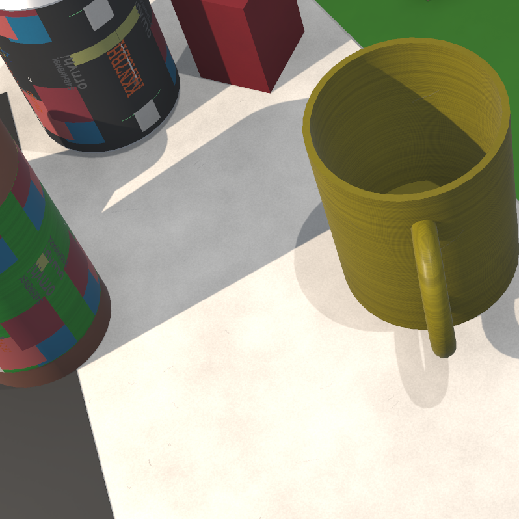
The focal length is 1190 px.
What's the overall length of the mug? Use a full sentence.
The span of the mug along its longest direction is 12.6 centimetres.
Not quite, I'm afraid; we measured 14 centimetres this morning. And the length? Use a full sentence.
Along its longest axis, the mug measures 14 centimetres.
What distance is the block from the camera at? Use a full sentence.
The depth at the block is 62 centimetres.
